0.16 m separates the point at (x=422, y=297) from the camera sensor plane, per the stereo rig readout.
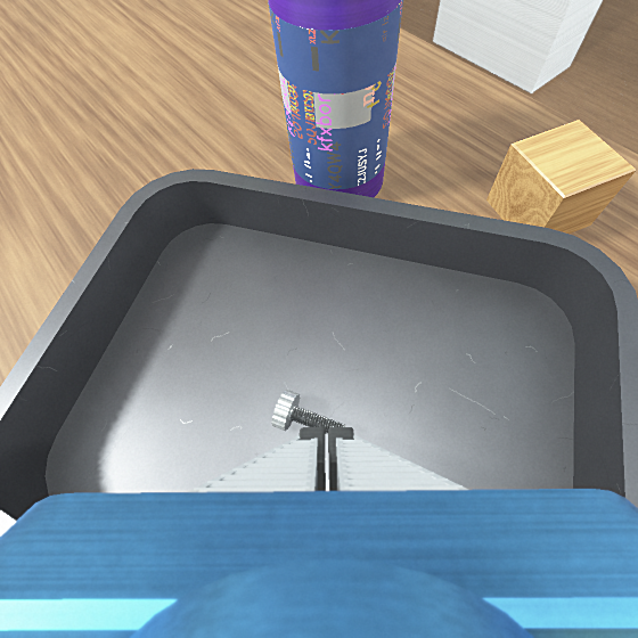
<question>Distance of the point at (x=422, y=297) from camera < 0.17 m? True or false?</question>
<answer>True</answer>
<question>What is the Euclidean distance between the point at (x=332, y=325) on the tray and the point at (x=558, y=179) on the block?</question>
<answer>0.1 m</answer>
